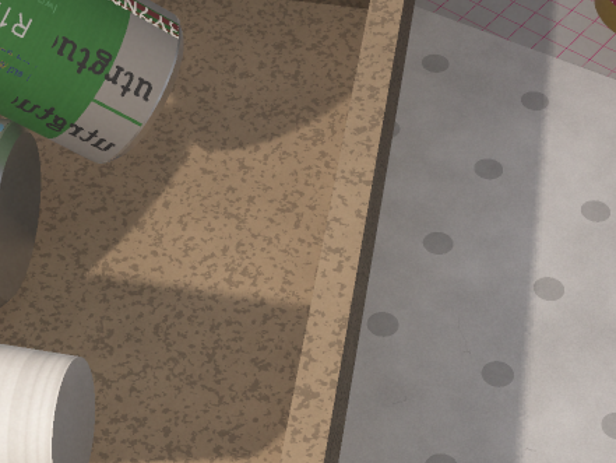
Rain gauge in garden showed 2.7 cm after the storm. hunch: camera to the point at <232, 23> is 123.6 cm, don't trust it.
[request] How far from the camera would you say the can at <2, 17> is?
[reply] Around 59.8 cm.
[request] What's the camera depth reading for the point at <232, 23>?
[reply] 78.9 cm from the camera.
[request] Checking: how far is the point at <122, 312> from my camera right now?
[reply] I'd estimate 66.7 cm.
